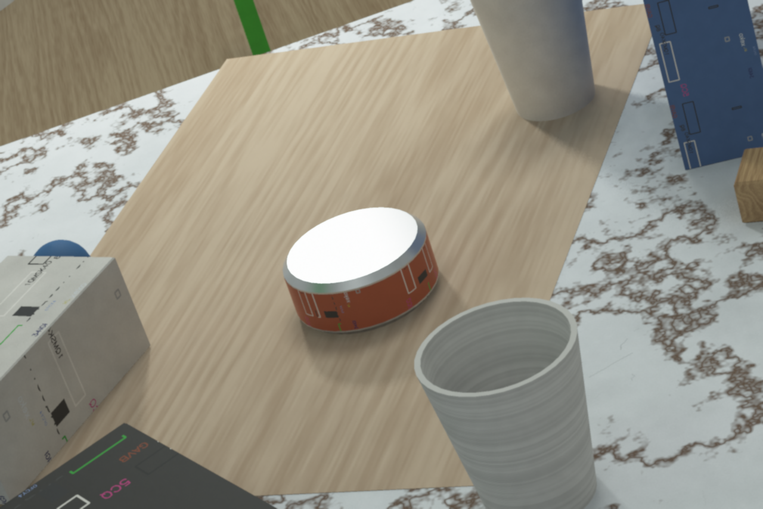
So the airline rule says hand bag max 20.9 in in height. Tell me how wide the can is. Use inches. 3.3
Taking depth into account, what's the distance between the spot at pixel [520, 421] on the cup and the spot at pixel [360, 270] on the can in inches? 9.7
